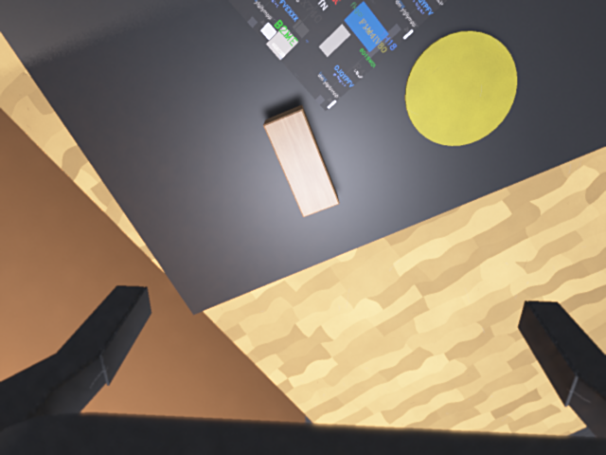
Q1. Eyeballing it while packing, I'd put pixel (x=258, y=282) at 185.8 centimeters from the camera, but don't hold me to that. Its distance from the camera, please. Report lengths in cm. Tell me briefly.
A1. About 47.7 centimeters.

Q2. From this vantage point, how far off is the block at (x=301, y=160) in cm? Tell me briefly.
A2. Depth: 39.7 centimeters.

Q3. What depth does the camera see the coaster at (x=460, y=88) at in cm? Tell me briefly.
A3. I'd estimate 39.2 centimeters.

